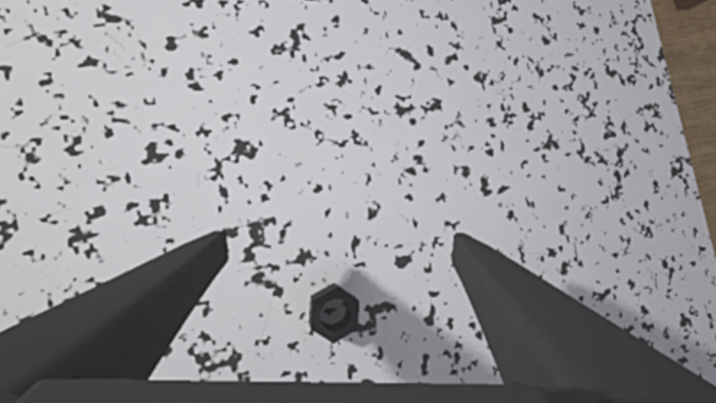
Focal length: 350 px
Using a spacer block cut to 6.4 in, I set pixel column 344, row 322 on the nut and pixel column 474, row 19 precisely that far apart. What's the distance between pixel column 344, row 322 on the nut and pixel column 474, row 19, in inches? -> Straight line: 6.4 in.
